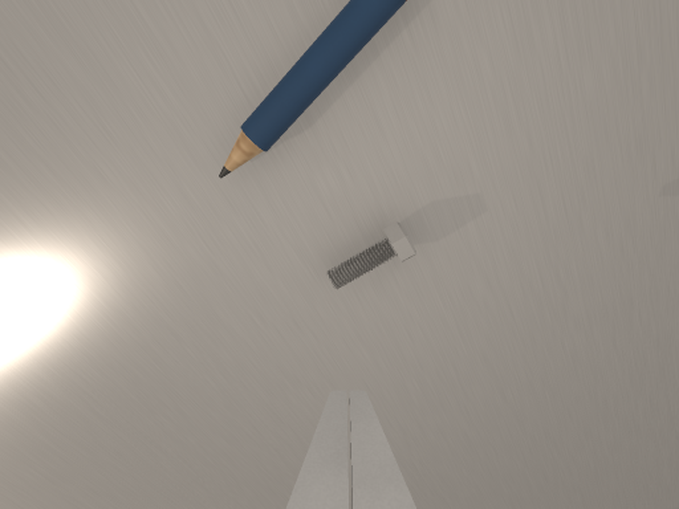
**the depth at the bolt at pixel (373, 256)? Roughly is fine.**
Approximately 16 centimetres

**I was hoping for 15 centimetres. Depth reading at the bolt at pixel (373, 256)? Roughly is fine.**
Approximately 16 centimetres

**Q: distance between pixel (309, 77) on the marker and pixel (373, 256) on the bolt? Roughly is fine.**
Approximately 9 centimetres

